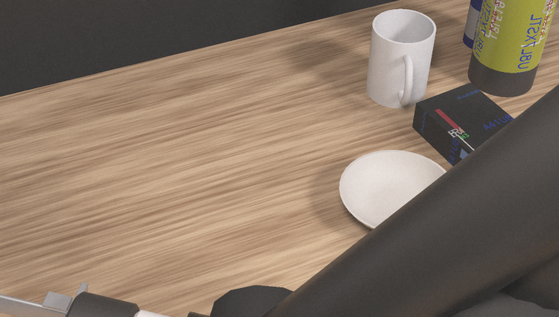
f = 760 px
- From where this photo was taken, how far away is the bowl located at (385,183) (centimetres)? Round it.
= 88
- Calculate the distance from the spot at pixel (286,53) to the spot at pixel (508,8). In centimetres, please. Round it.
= 31
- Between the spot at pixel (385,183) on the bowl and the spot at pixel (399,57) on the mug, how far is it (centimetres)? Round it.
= 16
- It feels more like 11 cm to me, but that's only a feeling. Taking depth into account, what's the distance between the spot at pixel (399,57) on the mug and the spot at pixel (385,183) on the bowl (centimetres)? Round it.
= 16
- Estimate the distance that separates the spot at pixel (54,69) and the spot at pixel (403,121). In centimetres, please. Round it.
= 51
